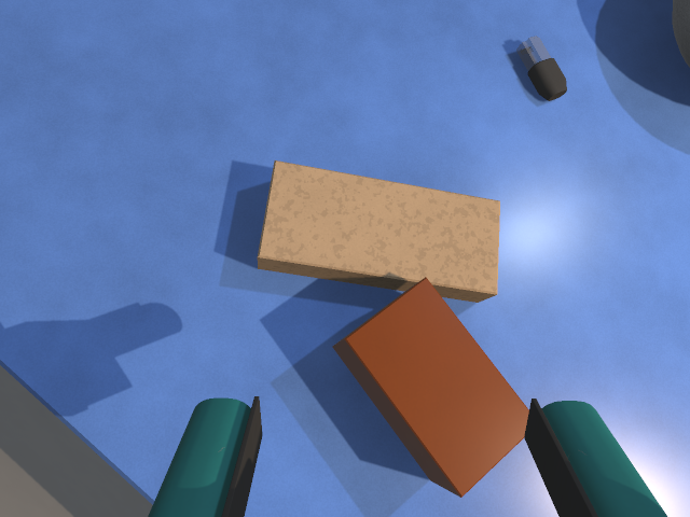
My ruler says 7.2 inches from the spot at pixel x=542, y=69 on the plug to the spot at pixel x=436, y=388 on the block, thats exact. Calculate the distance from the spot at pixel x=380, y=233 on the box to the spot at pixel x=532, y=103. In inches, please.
5
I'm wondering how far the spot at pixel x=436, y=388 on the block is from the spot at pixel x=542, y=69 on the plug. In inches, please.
7.2
